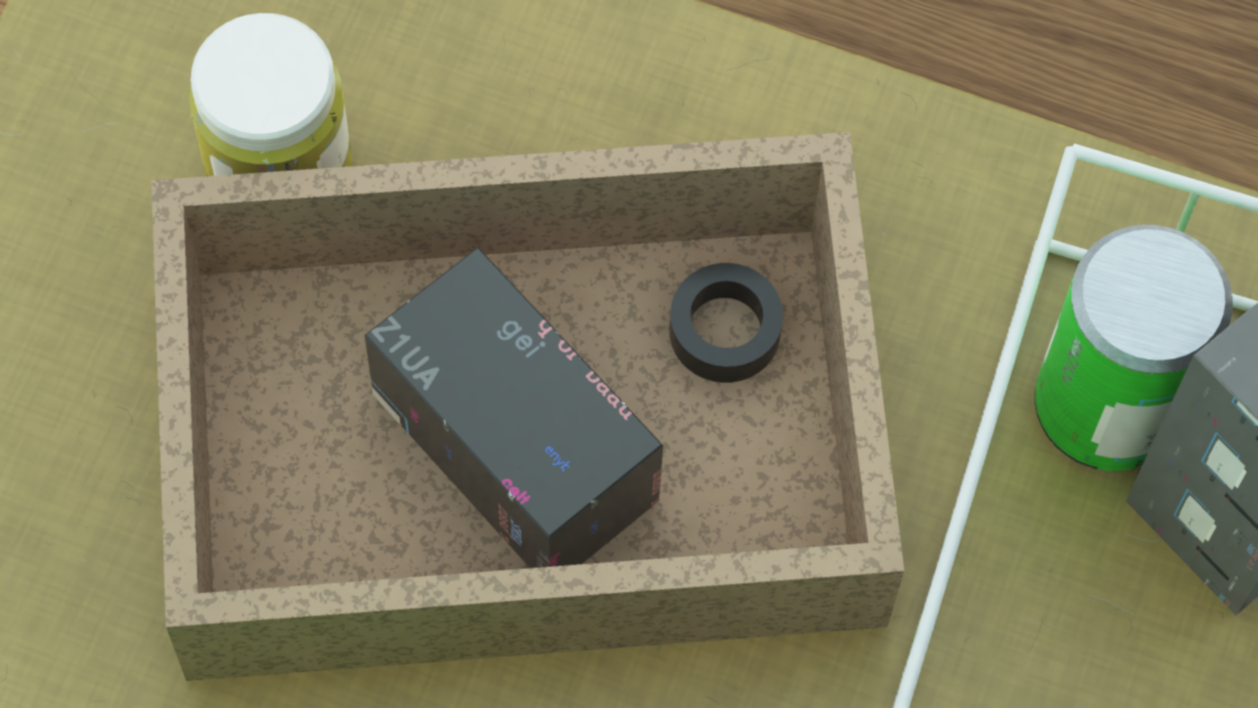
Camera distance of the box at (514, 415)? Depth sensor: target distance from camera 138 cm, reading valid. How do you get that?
Distance from the camera = 138.0 cm (given)
There's nothing to calculate: the depth is 138.0 cm.
